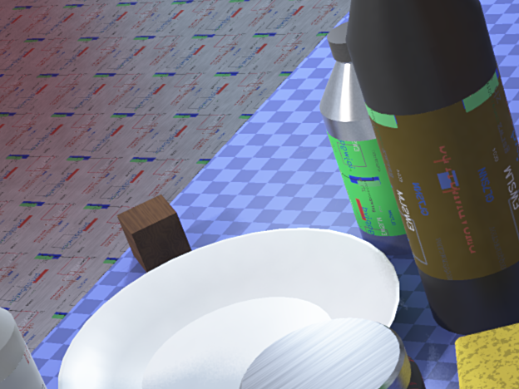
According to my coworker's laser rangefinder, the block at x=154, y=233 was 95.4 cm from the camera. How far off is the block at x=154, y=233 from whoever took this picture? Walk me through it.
Depth ≈ 95.4 cm (your figure)
So the depth is 95.4 cm.
